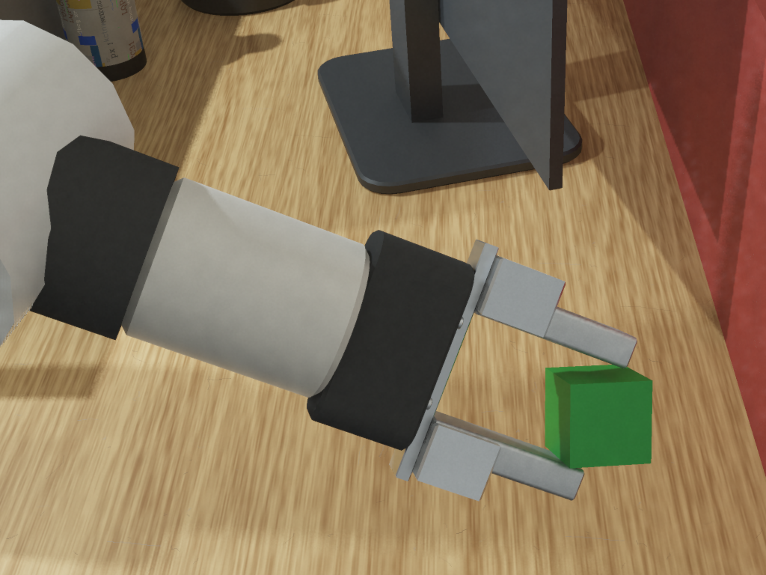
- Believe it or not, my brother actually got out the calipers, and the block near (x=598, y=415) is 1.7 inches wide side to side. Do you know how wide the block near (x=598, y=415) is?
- Using the given value, 1.7 inches.
